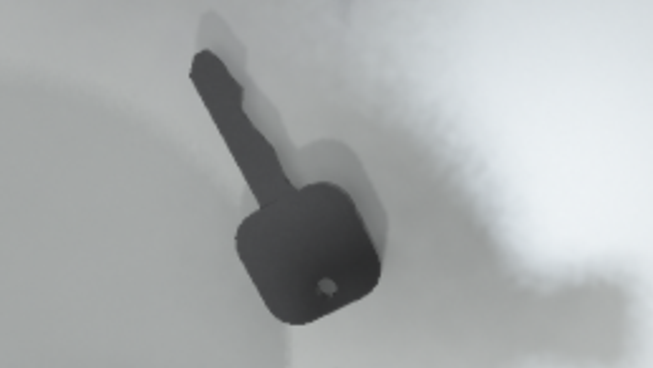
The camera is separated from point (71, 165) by 6.6 in.
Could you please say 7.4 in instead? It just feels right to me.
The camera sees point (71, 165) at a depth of 6.6 in.
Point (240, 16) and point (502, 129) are 2.1 in apart.
